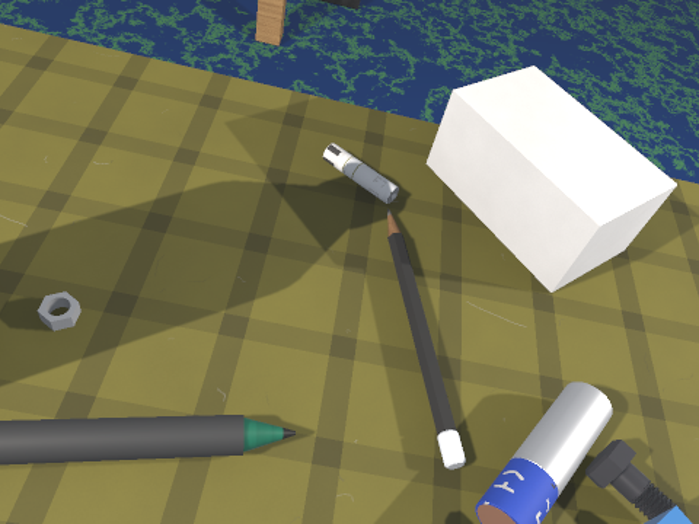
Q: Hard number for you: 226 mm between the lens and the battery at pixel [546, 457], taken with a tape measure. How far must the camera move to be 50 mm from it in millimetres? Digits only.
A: 176
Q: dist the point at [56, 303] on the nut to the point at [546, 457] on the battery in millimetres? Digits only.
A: 199
